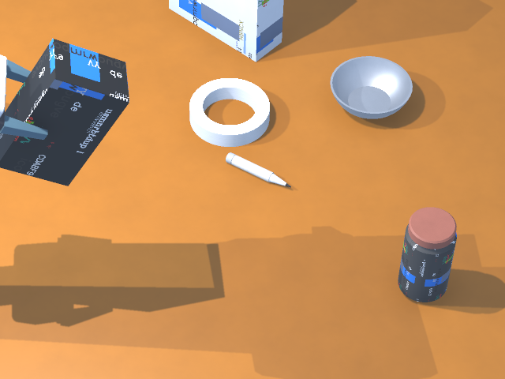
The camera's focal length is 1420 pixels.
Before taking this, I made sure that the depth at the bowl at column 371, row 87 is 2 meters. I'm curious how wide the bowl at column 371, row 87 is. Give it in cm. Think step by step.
Distance = 200.0 cm (your figure)
Endpoints: (331, 87), (412, 87)
Apparent size = 412 - 331 = 81 px
Real size = distance * apparent size / focal length = 200.0 * 81 / 1420 = 11.4 cm
